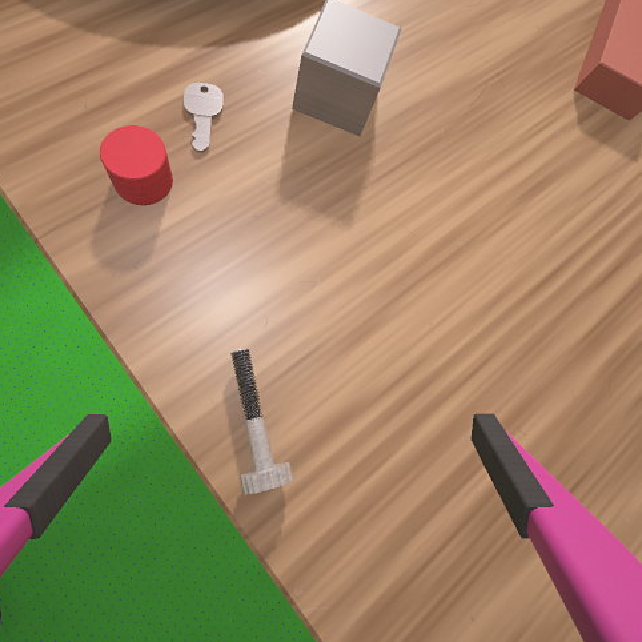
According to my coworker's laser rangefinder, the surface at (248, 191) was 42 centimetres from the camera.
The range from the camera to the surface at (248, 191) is 42 centimetres.
